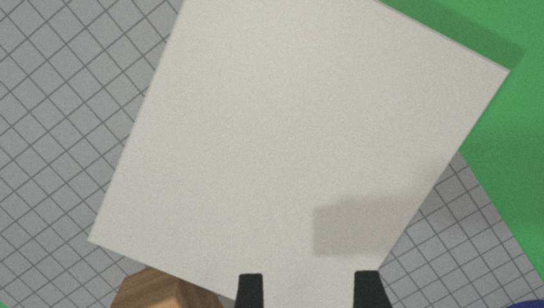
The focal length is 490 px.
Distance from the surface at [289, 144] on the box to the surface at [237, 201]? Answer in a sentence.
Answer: The distance from the surface at [289, 144] on the box to the surface at [237, 201] is 2.9cm.
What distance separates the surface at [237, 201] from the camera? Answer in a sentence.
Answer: The range from the camera to the surface at [237, 201] is 17.9cm.
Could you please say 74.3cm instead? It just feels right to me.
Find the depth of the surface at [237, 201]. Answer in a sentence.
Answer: In camera coordinates, the surface at [237, 201] has a depth of 17.9cm.
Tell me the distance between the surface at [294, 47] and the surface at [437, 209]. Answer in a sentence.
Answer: Between the surface at [294, 47] and the surface at [437, 209], the distance is 10cm.
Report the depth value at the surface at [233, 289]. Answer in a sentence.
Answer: The distance between the lens and the surface at [233, 289] is 19.2cm.
